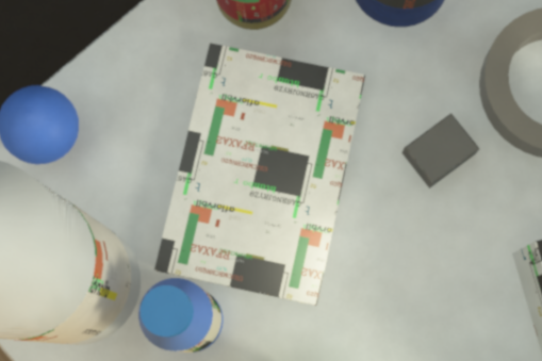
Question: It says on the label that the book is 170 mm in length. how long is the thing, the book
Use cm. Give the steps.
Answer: True span = 17.0 cm (given)
Answer: 17.0 cm
